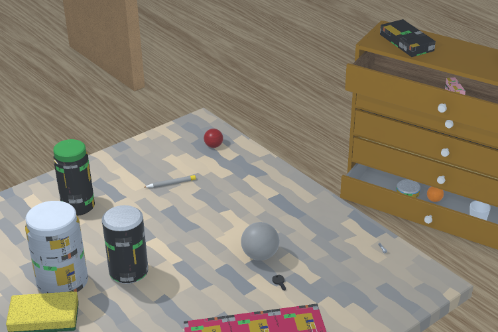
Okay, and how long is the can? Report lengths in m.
Approx. 0.13 metres.

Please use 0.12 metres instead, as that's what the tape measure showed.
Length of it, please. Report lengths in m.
0.12 metres.

